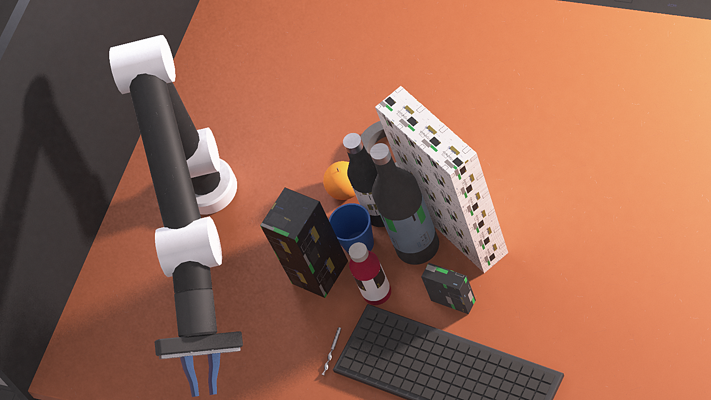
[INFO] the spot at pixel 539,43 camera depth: 3.17 m.
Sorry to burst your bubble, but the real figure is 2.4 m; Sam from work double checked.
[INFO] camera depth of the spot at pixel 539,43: 2.4 m.
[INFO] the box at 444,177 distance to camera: 2.07 m.
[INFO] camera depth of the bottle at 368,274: 2.18 m.
